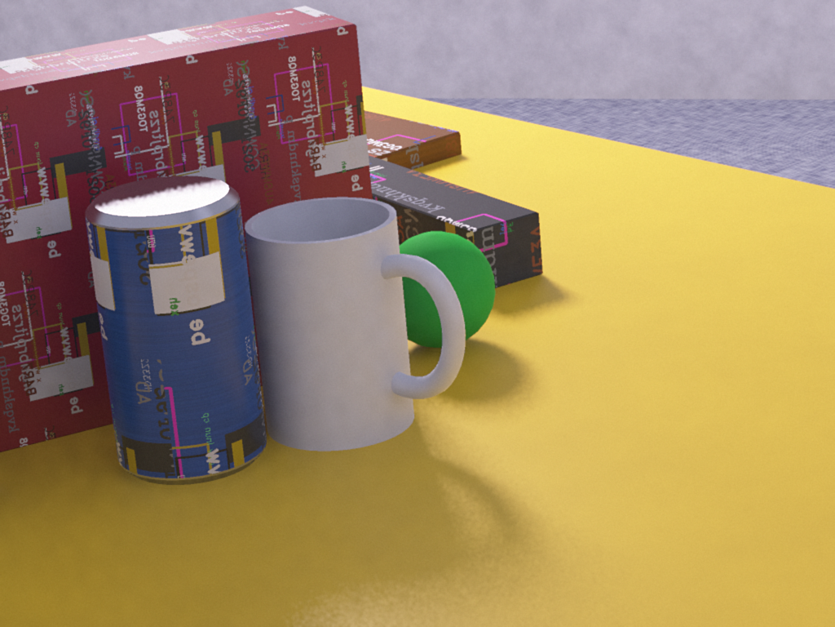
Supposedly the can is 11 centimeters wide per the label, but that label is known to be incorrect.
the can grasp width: 6 centimeters
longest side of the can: 13 centimeters
